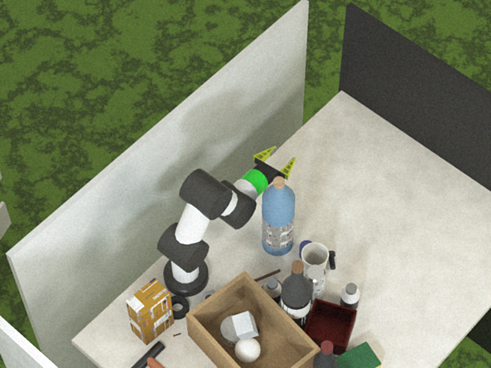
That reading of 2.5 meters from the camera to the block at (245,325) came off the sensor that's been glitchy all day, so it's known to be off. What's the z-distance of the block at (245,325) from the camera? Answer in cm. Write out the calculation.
Real size: about 5.2 cm
Endpoints: (235, 328), (254, 322)
Size in pixels = sqrt((254 - 235)^2 + (328 - 322)^2) = 20 px
Focal length: about 1160 px
Depth = focal length * real size / size in pixels = 1160 * 5.2 / 20 = 301.6 cm
